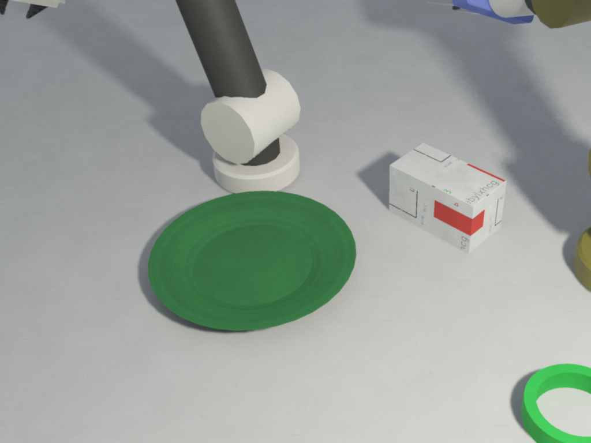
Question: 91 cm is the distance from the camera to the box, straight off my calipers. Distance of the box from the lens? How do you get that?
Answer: Depth = 91.0 cm (from the question)
So the depth is 91.0 cm.
